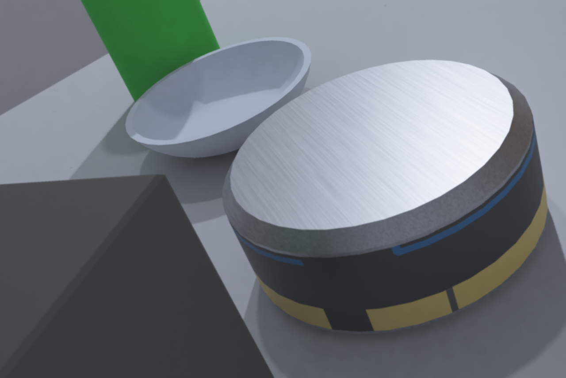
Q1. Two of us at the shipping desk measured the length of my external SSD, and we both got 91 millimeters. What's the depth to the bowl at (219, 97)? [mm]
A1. 313 millimeters

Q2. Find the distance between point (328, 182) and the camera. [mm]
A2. 173 millimeters

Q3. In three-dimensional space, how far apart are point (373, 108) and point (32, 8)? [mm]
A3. 2823 millimeters

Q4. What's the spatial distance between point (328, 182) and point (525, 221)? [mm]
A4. 48 millimeters

